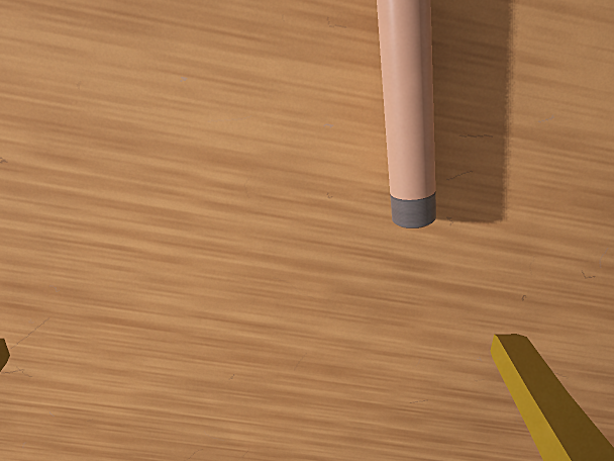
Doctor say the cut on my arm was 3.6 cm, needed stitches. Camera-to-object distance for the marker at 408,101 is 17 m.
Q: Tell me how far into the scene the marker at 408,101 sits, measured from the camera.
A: I think there's been a mix-up: it looks like 17.2 cm, not 17 m.
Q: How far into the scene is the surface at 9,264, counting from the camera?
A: ~21.9 cm
